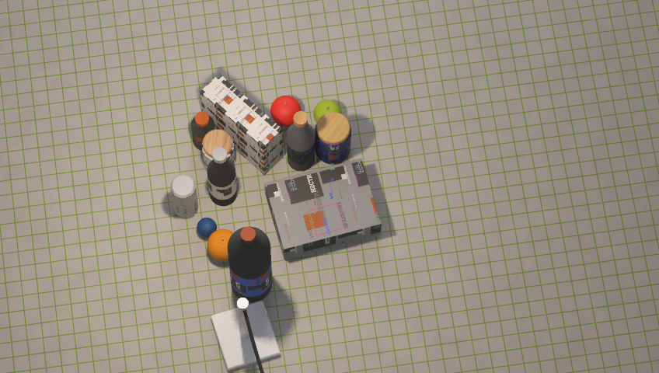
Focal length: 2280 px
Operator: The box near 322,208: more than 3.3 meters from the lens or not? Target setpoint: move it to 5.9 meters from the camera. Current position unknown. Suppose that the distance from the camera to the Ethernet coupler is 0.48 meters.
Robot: yes
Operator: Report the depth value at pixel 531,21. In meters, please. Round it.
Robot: 5.1 meters
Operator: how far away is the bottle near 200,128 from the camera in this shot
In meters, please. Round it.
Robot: 4.9 meters
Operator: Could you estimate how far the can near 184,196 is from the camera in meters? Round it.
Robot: 4.8 meters
